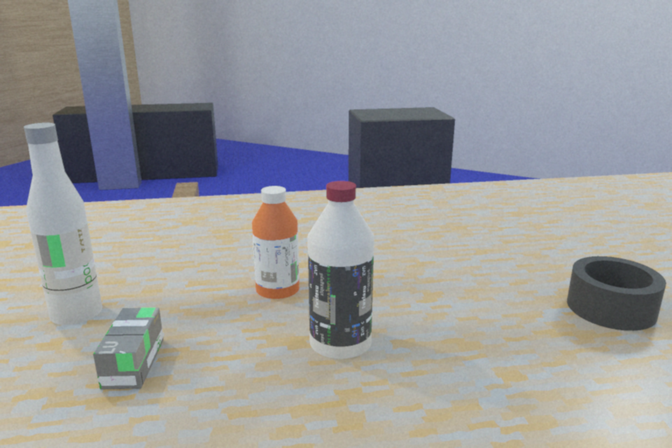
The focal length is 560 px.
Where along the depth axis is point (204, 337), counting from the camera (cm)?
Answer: 63.4 cm.
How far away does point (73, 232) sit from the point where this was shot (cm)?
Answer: 62.8 cm.
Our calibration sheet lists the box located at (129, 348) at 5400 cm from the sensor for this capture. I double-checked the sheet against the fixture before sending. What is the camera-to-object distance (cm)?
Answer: About 53.8 cm, going by the photo. Is 5400 cm a typo?
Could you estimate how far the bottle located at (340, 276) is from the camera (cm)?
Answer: 55.9 cm.
